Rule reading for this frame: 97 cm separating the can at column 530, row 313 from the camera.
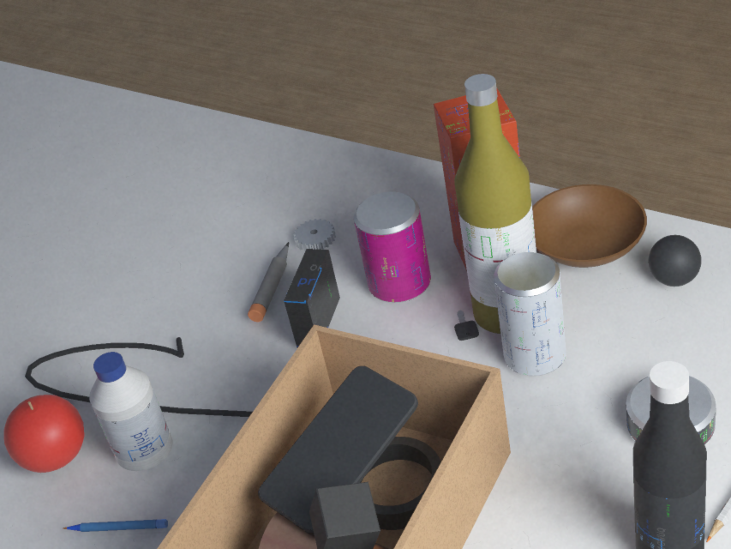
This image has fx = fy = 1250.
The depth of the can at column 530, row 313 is 97 cm.
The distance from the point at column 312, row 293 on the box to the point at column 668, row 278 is 29.9 cm.
